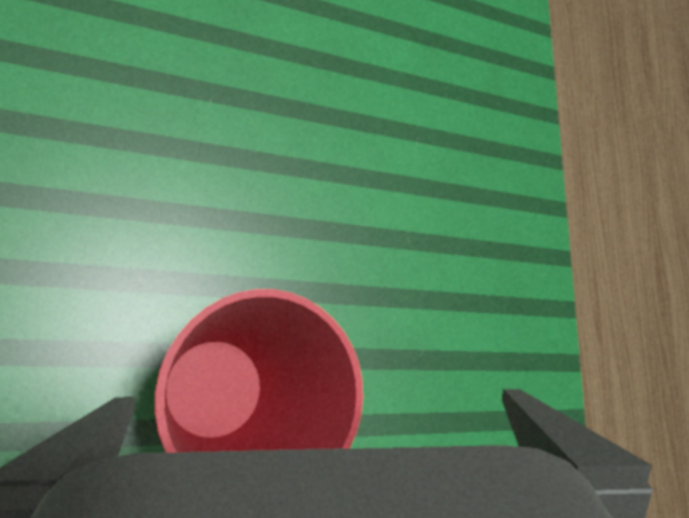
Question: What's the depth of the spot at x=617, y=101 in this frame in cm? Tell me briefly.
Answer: About 180.8 centimetres.

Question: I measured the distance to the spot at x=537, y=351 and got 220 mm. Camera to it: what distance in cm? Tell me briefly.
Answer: 22 centimetres, going by the figure you gave.

